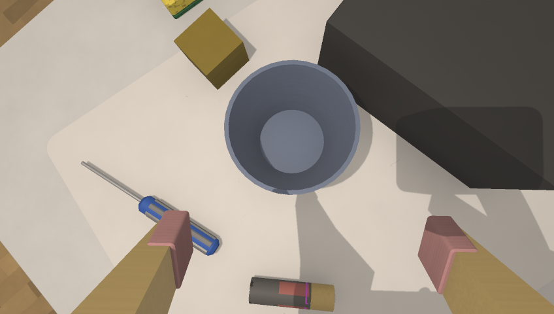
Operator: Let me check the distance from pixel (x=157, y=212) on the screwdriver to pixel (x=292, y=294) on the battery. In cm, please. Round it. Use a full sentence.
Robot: In the real scene, pixel (x=157, y=212) on the screwdriver and pixel (x=292, y=294) on the battery are separated by 13 centimetres, point to point.
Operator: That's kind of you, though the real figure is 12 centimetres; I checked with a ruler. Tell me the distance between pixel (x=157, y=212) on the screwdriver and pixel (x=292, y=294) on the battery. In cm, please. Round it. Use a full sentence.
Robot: Between pixel (x=157, y=212) on the screwdriver and pixel (x=292, y=294) on the battery, the distance is 12 centimetres.
